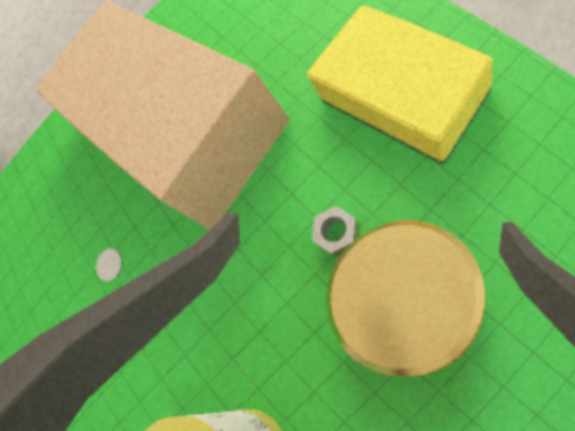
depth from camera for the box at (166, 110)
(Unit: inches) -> approx. 12.1 inches
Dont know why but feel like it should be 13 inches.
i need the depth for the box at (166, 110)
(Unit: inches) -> approx. 12.1 inches
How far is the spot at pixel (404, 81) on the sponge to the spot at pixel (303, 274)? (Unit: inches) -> approx. 5.3 inches
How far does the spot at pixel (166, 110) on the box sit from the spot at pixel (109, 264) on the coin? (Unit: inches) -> approx. 5.3 inches
